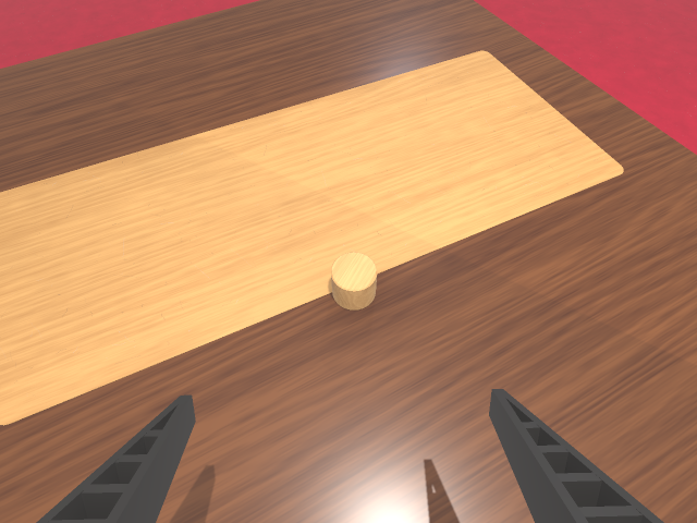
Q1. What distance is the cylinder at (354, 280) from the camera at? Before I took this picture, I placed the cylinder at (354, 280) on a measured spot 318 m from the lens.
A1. That 318 m doesn't fit this picture. I'd estimate 318 mm.

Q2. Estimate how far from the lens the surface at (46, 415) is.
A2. 297 mm

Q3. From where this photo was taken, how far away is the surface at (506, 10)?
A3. 1941 mm

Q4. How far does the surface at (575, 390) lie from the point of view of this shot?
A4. 303 mm

